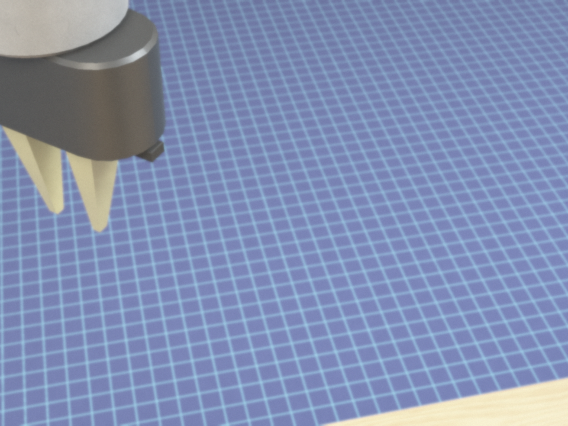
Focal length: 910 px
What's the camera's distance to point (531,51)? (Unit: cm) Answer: about 211.3 cm
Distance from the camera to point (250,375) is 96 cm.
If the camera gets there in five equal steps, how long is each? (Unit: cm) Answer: 19.2 cm
